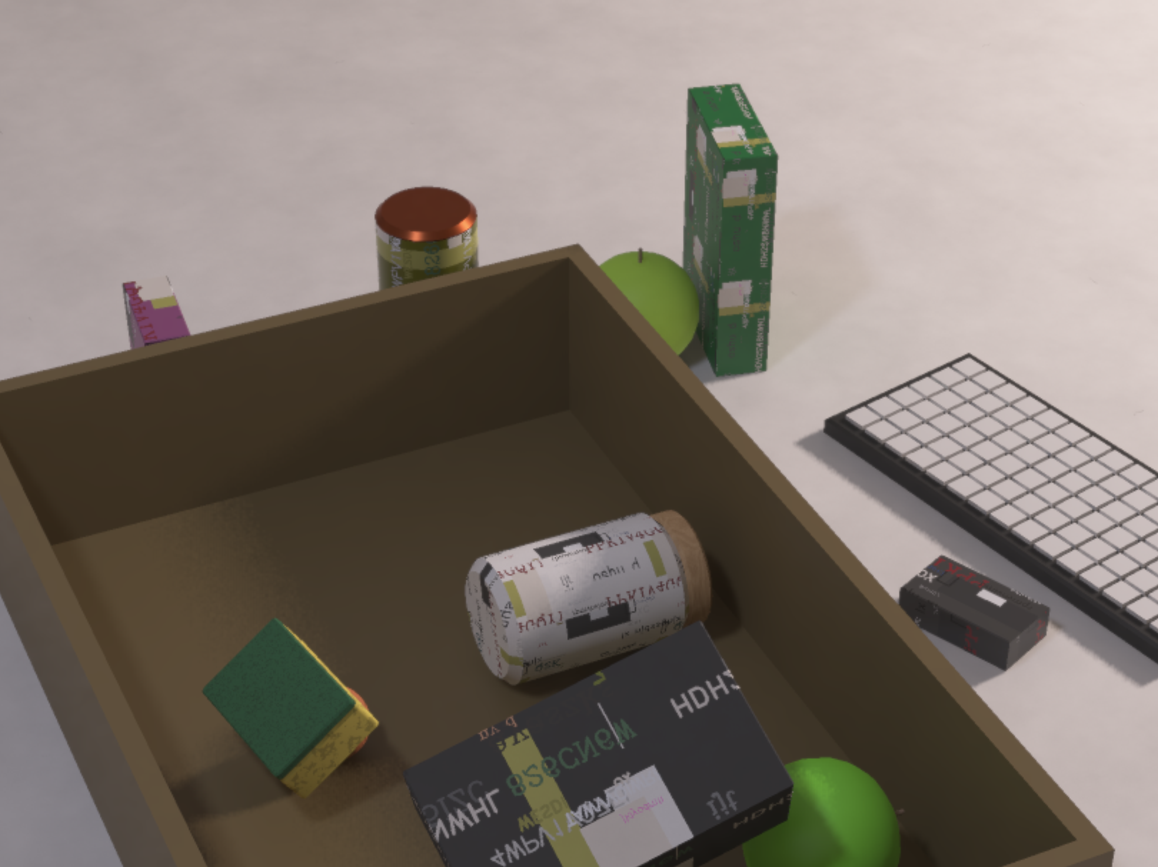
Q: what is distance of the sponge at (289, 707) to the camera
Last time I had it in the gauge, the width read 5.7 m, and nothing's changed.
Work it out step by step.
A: 5.7 m can't be right, so I'll go by the picture.
Real size: about 5.7 cm
Edges: (251, 746), (327, 669)
Apparent size = sqrt((327 - 251)^2 + (746 - 669)^2) = 108 px
Focal length: about 2530 px
Distance from the camera = focal length * real size / apparent size = 2530 * 5.7 / 108 = 133.5 cm
